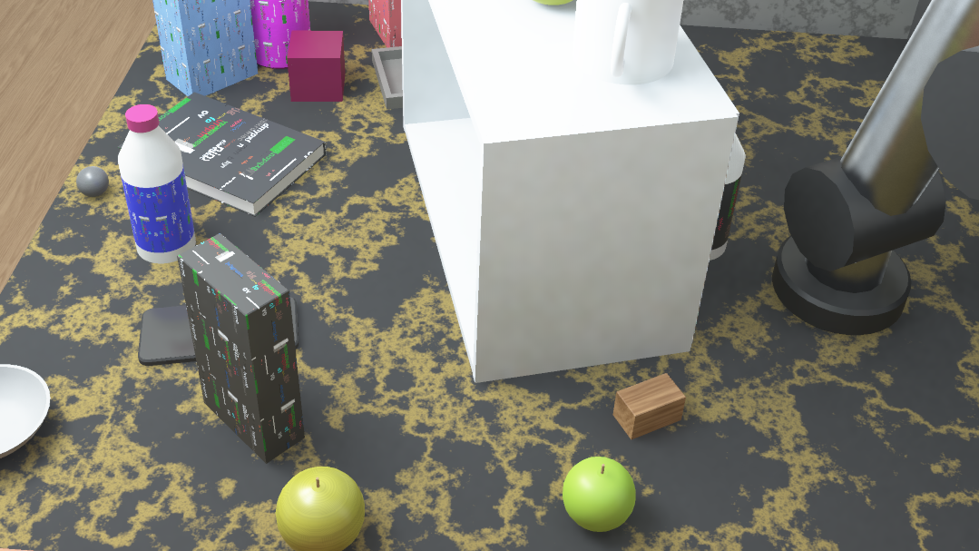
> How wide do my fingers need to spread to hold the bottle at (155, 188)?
2.3 inches.
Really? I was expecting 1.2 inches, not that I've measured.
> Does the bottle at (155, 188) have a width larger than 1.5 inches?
Yes.
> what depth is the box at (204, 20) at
54.4 inches.
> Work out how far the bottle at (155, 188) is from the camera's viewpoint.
44.8 inches.
